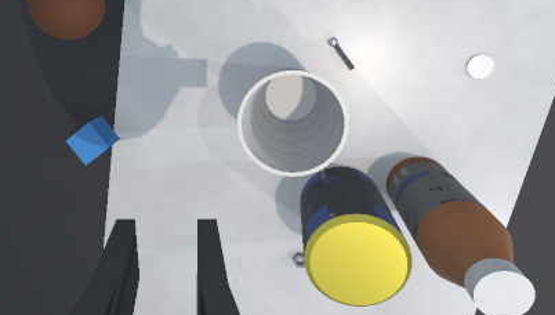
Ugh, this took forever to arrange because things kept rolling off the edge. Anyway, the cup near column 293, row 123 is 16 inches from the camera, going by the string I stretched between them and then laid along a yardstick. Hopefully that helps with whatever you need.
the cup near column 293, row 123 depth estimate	16 inches
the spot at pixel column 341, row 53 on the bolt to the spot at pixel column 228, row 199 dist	7.2 inches
